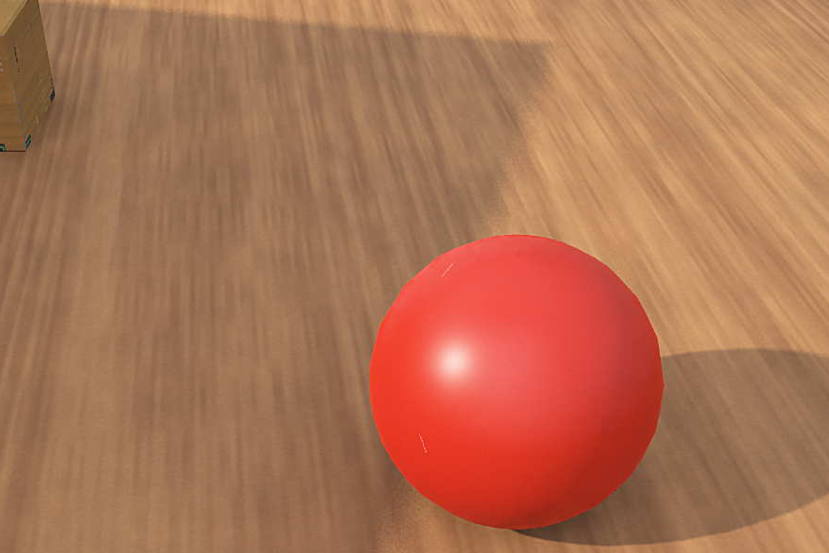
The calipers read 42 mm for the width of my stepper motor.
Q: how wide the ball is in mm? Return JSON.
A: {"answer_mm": 54}
